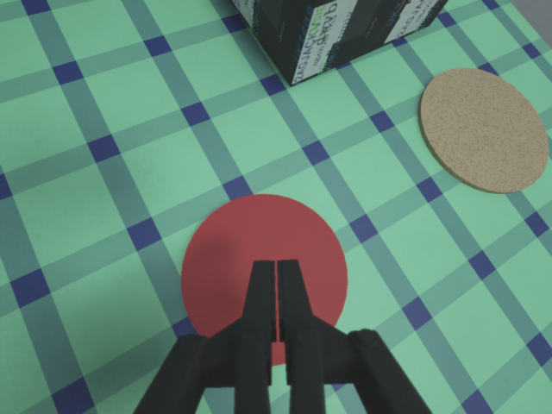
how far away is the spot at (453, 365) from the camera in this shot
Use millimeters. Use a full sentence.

The spot at (453, 365) sits 164 mm from the camera.

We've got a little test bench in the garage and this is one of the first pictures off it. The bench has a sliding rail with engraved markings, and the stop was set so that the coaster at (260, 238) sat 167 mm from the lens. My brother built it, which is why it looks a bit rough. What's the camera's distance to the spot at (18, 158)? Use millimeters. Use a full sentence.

The spot at (18, 158) sits 163 mm from the camera.

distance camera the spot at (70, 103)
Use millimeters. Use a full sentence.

The spot at (70, 103) is at a depth of 177 mm.

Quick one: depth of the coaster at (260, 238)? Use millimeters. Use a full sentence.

The coaster at (260, 238) is at a depth of 167 mm.

